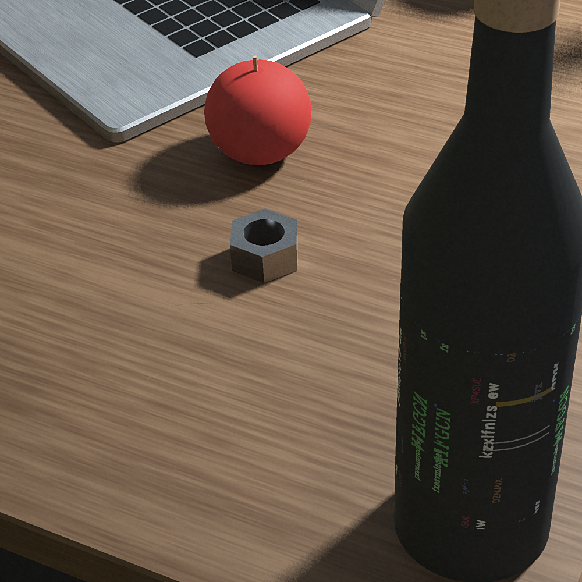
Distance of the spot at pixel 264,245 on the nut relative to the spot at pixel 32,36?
300mm

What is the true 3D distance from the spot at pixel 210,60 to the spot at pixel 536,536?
456mm

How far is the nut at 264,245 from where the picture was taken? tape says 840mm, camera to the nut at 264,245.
840mm

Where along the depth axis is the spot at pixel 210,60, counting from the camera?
1006mm

